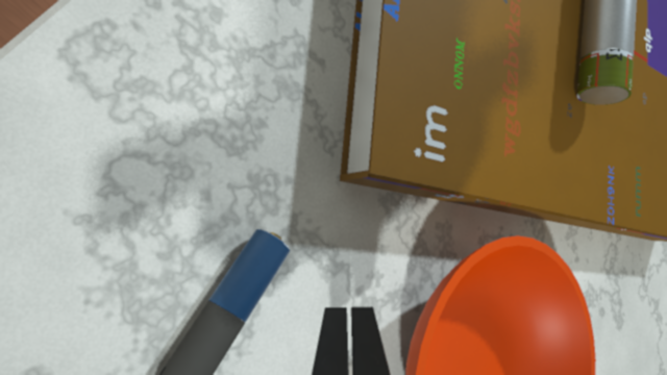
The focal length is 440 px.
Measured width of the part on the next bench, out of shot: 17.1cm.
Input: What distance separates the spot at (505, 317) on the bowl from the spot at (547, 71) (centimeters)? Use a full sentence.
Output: Measured in 3D, the distance from the spot at (505, 317) on the bowl to the spot at (547, 71) is 9.5cm.
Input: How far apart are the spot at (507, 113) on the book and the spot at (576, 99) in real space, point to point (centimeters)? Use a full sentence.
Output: From the spot at (507, 113) on the book to the spot at (576, 99) it is 4.7cm.
